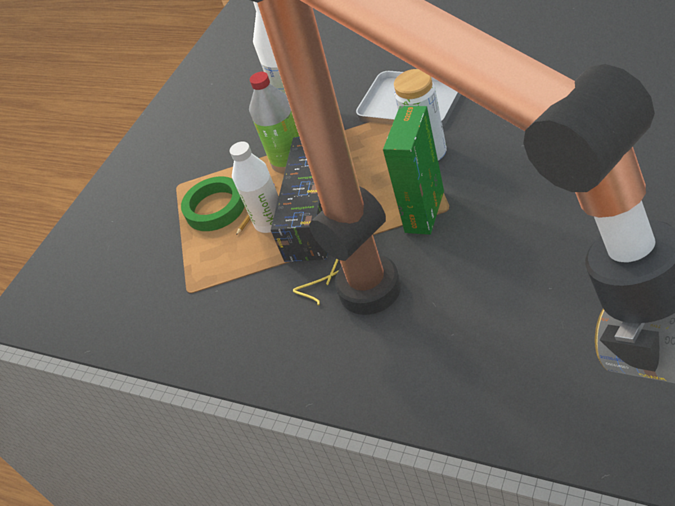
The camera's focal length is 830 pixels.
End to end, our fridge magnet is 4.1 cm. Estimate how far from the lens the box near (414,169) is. 115.7 cm.
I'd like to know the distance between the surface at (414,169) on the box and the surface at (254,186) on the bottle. 25.8 cm.
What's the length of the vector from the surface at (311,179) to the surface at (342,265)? 19.6 cm.
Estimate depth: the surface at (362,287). 116.3 cm.
